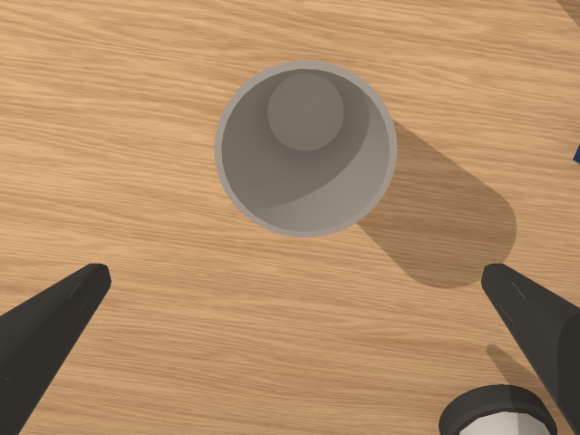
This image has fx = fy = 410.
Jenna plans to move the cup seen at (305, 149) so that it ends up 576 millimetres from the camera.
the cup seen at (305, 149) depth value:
252 millimetres
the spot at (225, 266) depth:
296 millimetres
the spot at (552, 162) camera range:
254 millimetres
